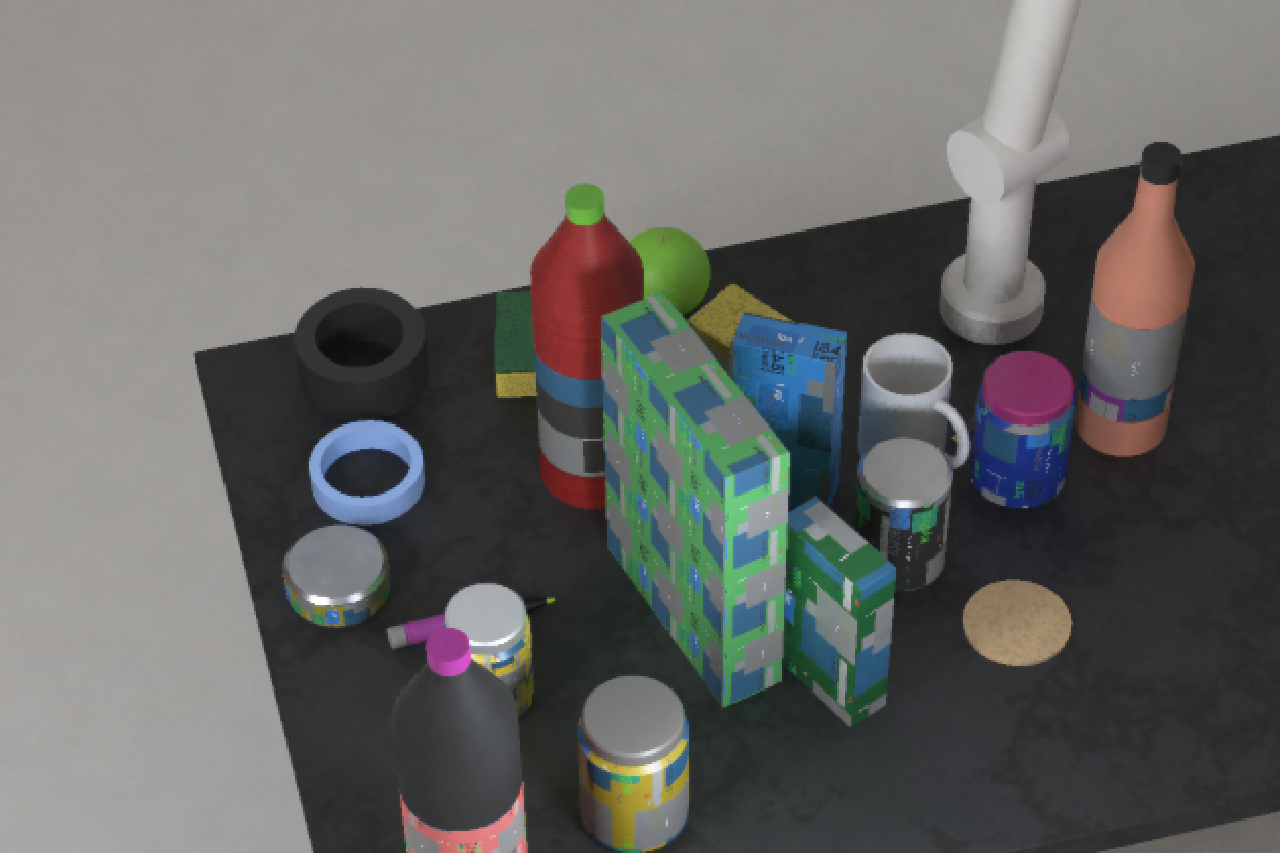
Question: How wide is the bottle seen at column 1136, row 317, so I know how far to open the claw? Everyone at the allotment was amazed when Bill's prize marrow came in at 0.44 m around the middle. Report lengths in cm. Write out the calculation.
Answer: Distance ≈ 252.4 cm
Edge pixels: (1093, 291), (1188, 306)
Span in pixels = sqrt((1188 - 1093)^2 + (306 - 291)^2) = 96 px
Focal length ≈ 3190 px
Physical span = distance * span in pixels / focal length = 252.4 * 96 / 3190 = 7.6 cm
